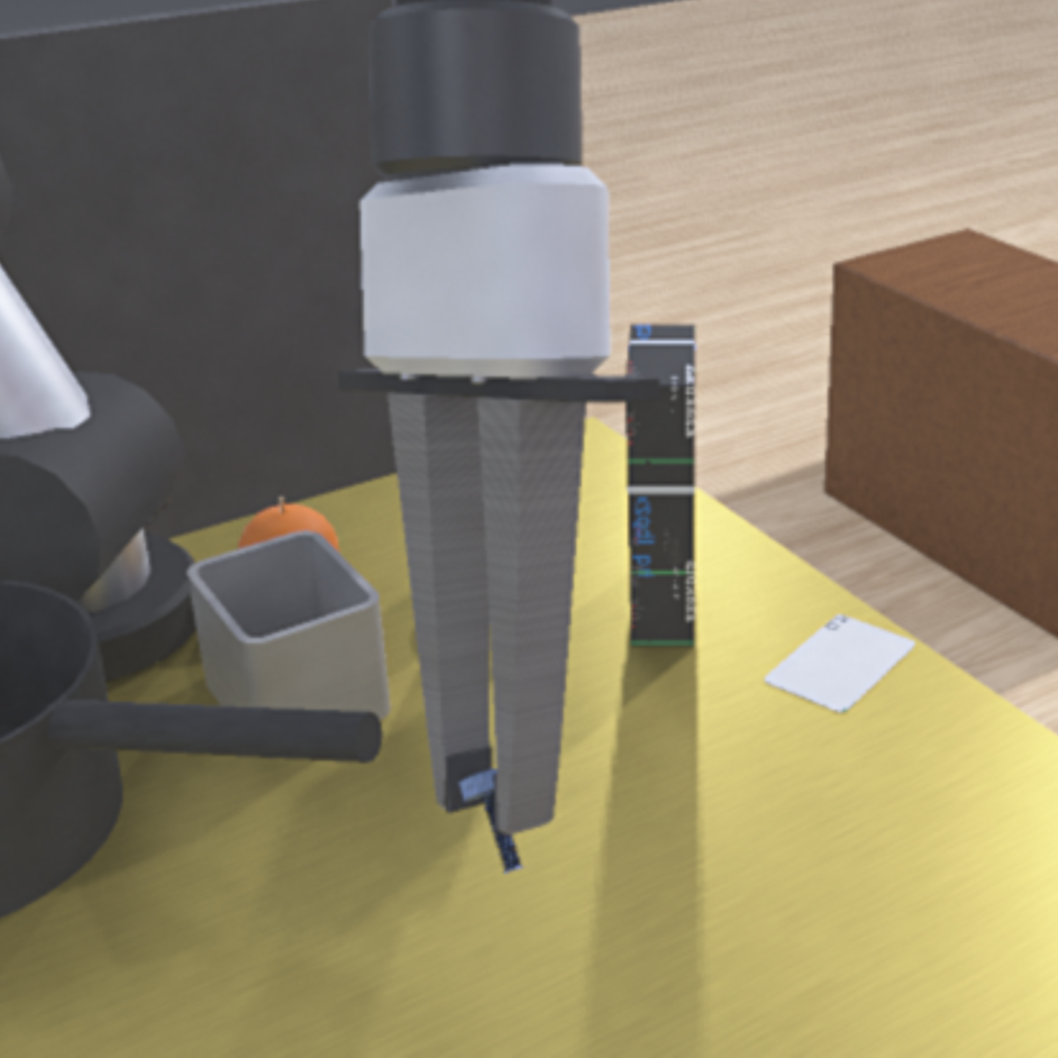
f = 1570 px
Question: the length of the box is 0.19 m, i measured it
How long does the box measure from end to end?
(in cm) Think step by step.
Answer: Physical size = 19.0 cm (your figure)
So the length is 19.0 cm.
